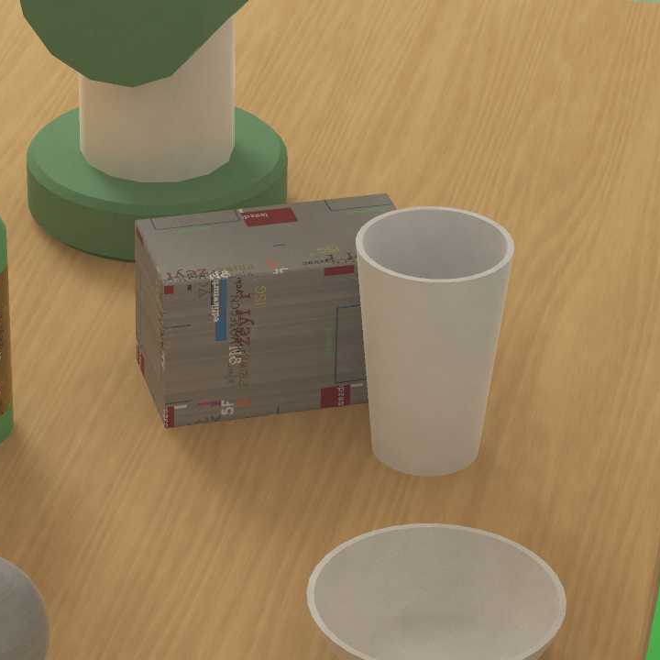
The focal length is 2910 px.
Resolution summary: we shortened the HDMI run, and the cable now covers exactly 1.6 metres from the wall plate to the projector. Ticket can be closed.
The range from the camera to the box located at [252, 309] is 1.38 metres.
